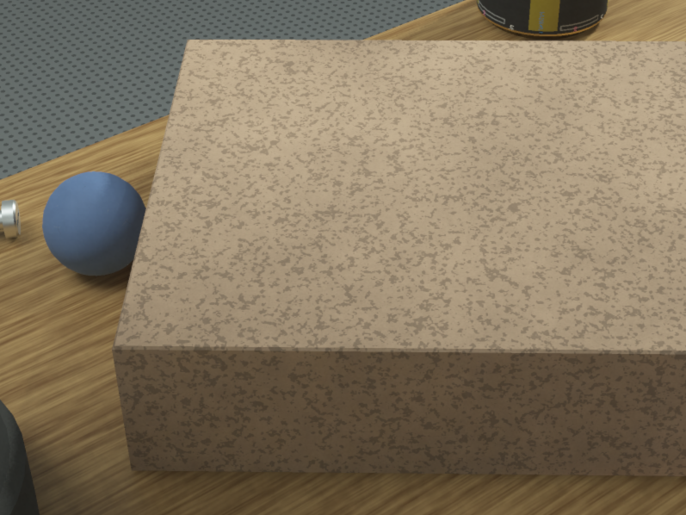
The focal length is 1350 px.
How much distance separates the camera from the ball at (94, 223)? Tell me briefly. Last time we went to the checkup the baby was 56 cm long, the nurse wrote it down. I'd say 49.8 cm.
